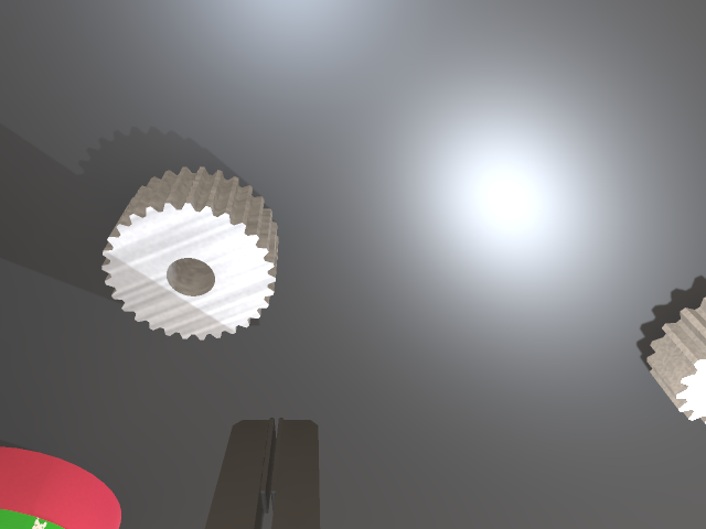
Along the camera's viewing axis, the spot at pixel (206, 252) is 8.2 centimetres out.
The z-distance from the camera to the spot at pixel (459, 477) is 14.7 centimetres.
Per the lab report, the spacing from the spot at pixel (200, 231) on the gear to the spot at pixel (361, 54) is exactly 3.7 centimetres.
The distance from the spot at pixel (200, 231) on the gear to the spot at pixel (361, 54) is 3.7 centimetres.
